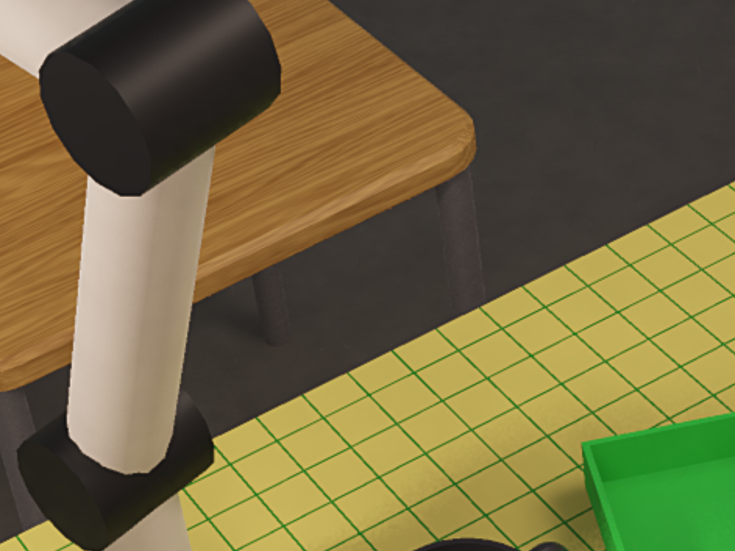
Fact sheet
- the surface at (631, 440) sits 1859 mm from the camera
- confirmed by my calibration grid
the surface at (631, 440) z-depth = 1859 mm
